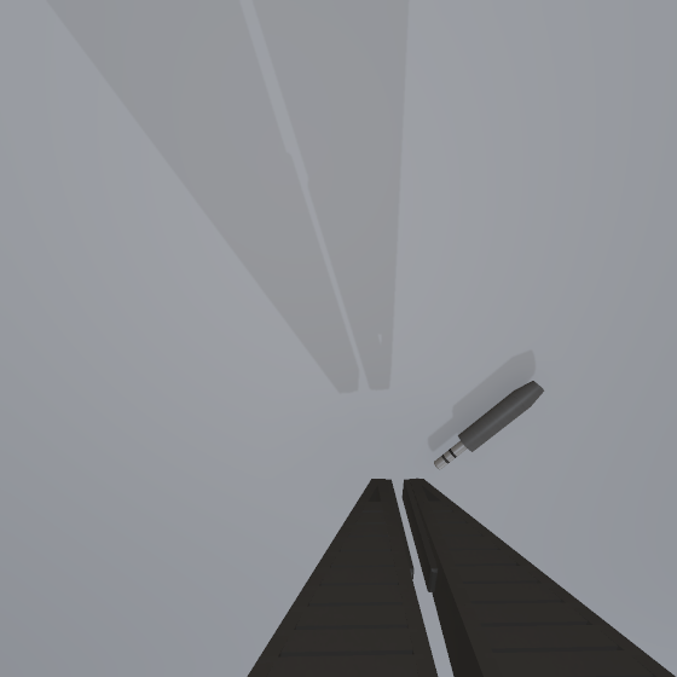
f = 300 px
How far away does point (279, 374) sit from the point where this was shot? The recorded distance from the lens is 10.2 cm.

10.2 cm.

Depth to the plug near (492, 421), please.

10.6 cm.

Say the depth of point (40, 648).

14.2 cm.

